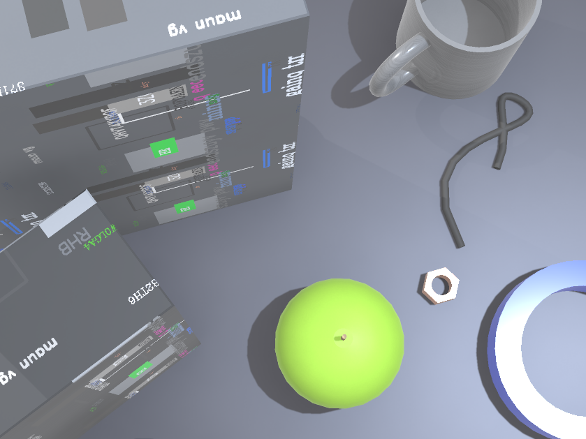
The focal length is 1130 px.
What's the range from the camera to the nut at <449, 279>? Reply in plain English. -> The depth of the nut at <449, 279> is 68 cm.
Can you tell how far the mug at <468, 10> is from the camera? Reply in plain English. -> Measured from the camera, the mug at <468, 10> is 72 cm away.
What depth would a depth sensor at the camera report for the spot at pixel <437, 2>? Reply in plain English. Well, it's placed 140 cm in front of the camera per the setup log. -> The distance from the camera to the spot at pixel <437, 2> is 140 cm.
